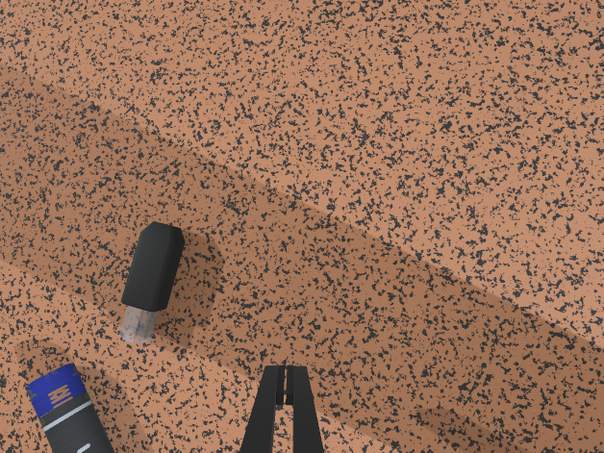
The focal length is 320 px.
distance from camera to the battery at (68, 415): 0.135 metres
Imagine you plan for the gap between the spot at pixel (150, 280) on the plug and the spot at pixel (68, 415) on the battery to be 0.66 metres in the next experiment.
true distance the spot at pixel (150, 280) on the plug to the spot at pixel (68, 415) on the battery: 0.064 metres
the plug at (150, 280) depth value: 0.141 metres
